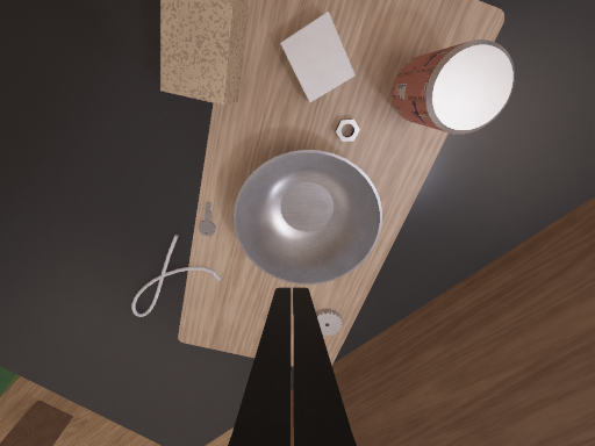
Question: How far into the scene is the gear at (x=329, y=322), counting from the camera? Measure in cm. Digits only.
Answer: 48.5

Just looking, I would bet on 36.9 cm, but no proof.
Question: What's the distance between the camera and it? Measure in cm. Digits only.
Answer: 48.5

